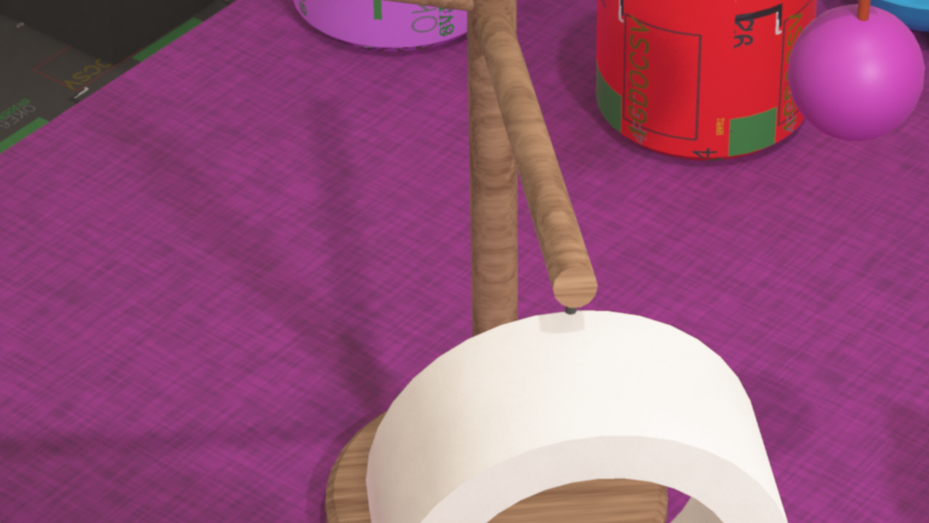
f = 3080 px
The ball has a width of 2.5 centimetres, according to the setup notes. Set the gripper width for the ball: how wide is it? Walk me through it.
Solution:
True size = 2.5 cm (given)
Answer: 2.5 cm
